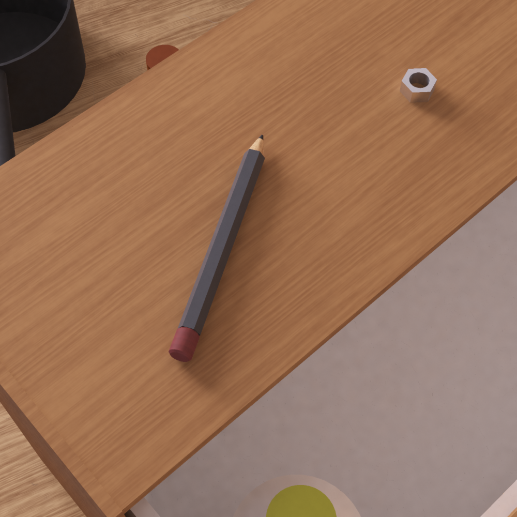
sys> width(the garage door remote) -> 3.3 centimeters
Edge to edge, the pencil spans 1 centimeter.
